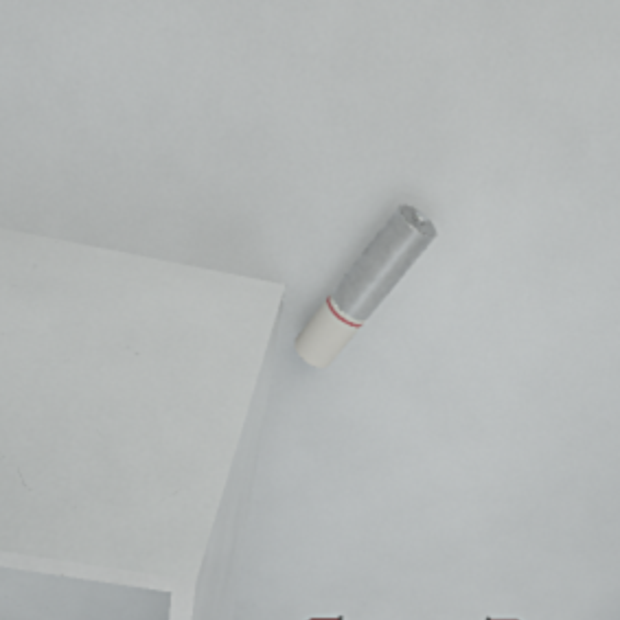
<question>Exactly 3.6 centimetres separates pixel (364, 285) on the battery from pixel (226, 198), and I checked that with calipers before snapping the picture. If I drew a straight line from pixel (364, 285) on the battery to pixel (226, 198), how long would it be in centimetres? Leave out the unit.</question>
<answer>3.6</answer>
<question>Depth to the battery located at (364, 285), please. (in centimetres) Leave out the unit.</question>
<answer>17.6</answer>
